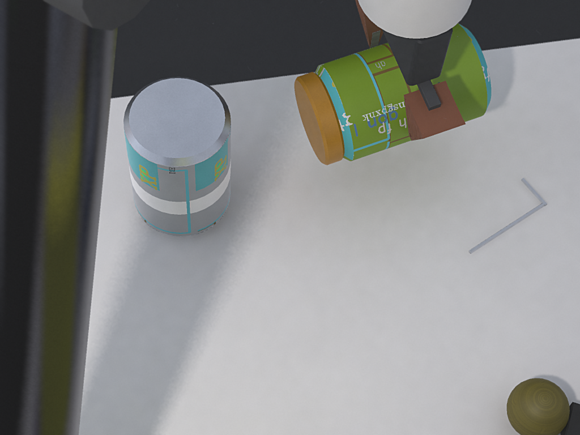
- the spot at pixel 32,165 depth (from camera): 14.7 inches
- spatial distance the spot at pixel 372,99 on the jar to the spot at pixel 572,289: 8.4 inches
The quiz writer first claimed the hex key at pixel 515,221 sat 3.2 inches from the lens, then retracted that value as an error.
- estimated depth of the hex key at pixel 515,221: 35.2 inches
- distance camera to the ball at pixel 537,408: 30.8 inches
